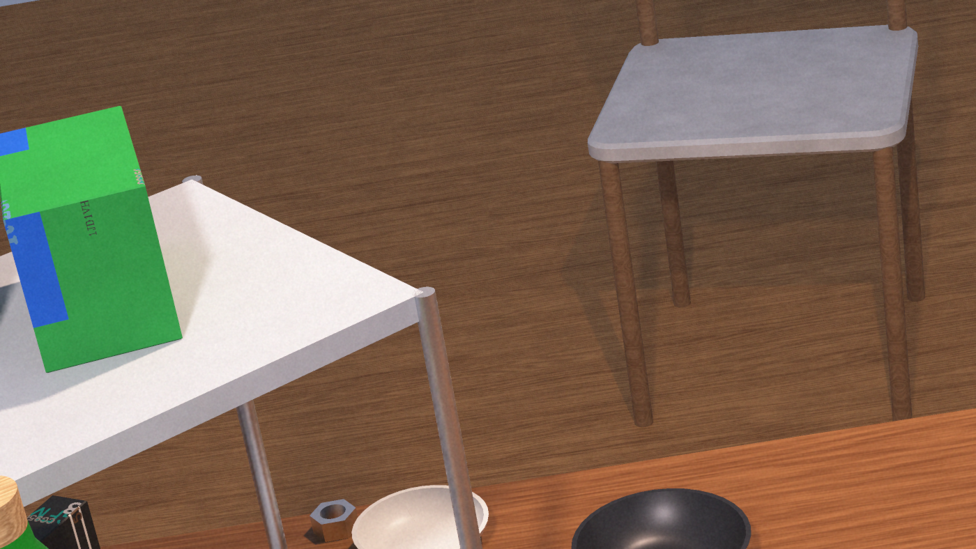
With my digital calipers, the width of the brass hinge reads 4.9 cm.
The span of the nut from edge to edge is 3 cm.
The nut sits 128 cm from the camera.
